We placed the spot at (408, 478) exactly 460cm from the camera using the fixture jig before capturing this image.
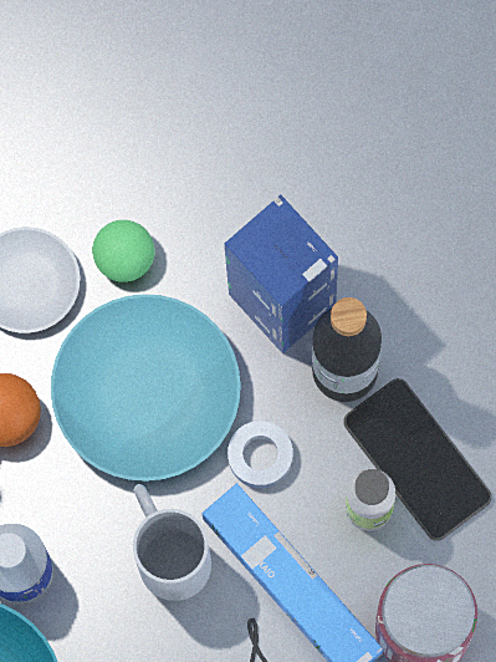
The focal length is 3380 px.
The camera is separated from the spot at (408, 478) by 460cm.
